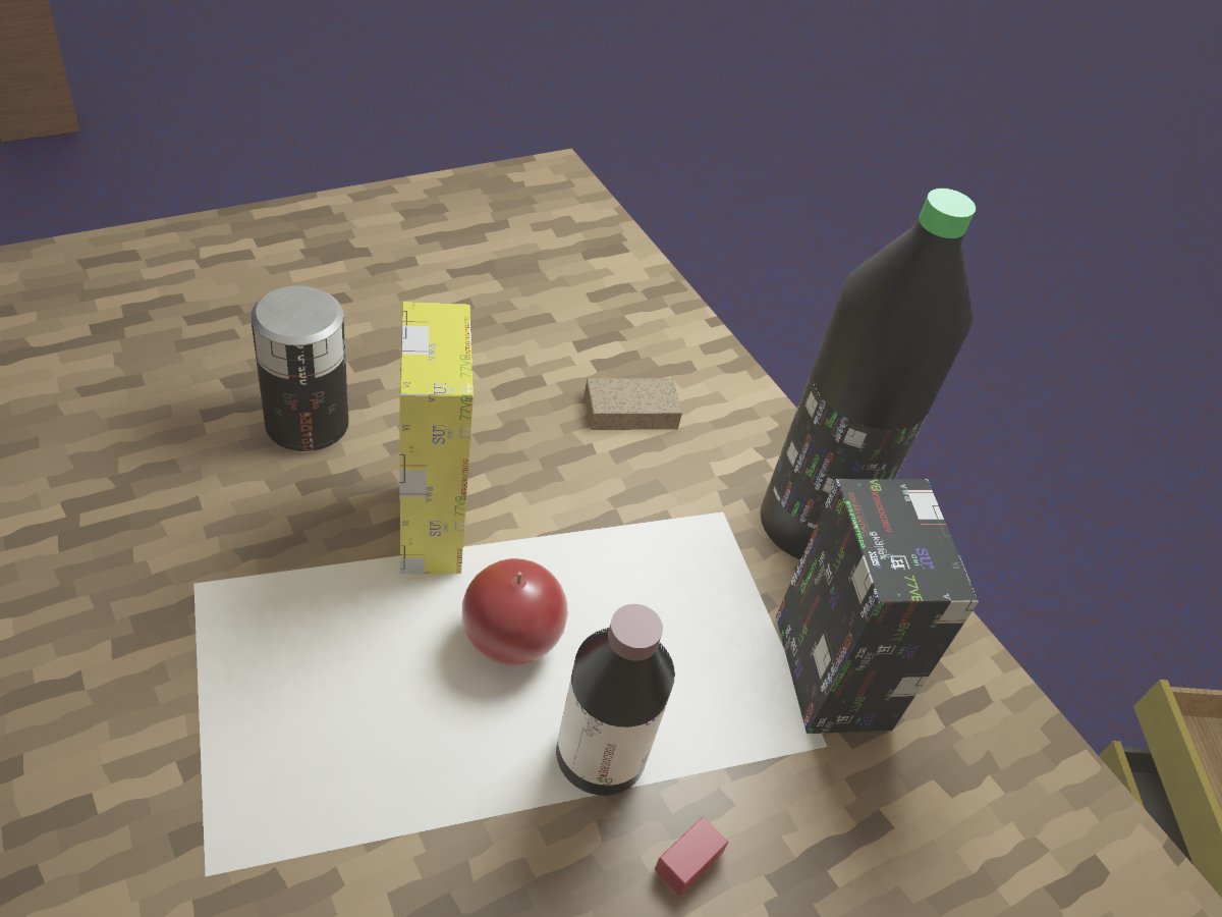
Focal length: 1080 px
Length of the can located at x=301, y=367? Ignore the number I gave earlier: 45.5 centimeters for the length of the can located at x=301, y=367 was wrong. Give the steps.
Distance ≈ 83.0 cm
Edge pixels: (293, 287), (311, 452)
Size in pixels = √((311 − 293)² + (452 − 287)²) = 166 px
Actual size = distance × size in pixels / focal length = 83.0 × 166 / 1080 = 12.8 cm
